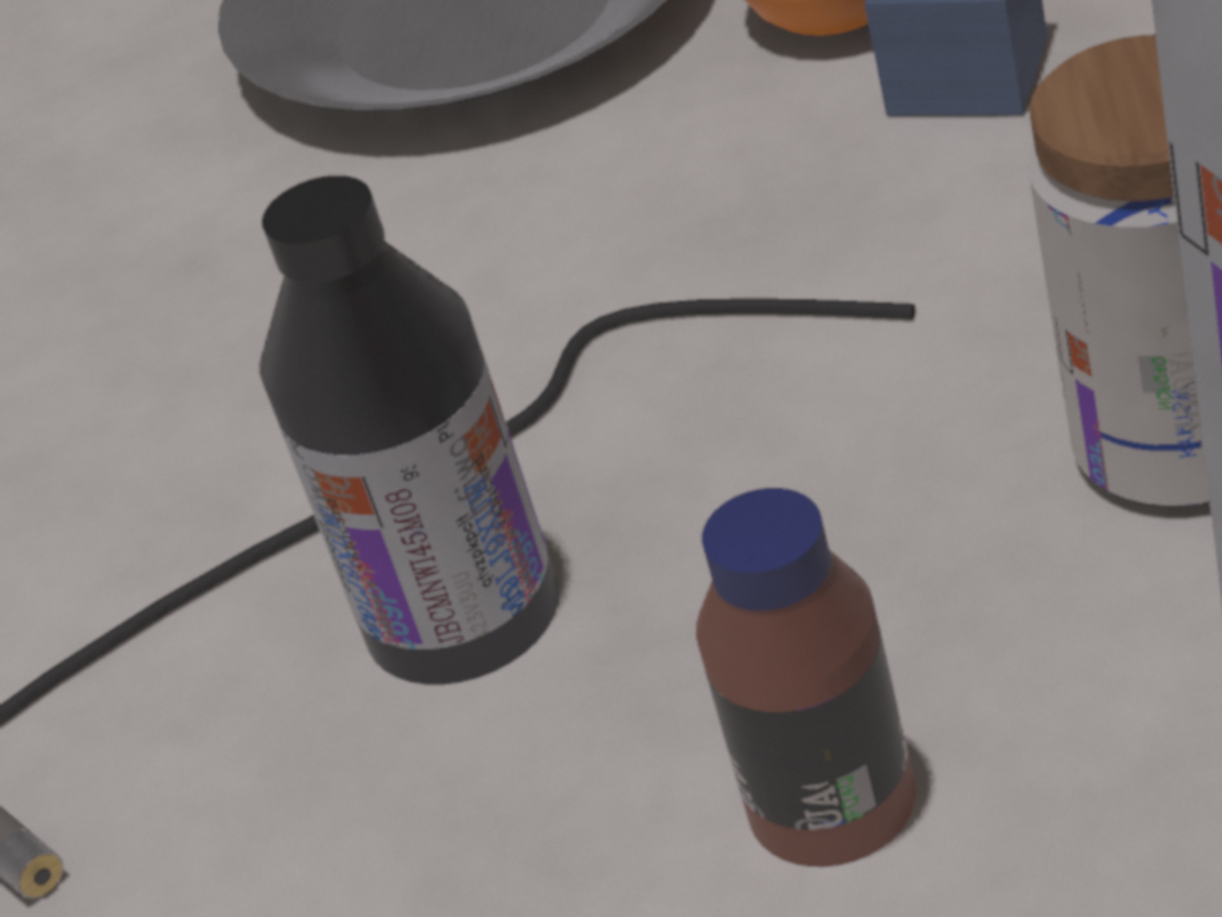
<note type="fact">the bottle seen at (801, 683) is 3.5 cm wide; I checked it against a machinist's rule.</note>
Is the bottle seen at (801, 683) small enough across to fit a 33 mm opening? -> no
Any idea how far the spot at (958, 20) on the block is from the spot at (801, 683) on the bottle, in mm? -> approx. 265 mm
